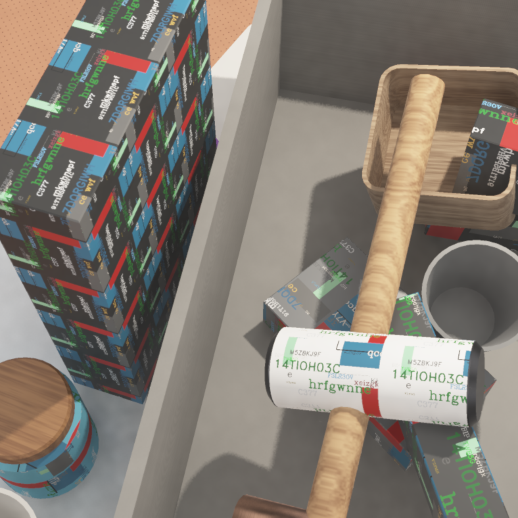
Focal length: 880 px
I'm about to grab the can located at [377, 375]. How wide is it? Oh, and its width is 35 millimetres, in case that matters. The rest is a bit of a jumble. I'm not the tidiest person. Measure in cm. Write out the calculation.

Real size ≈ 3.5 cm (given)
No estimate is needed, so the answer is 3.5 cm.
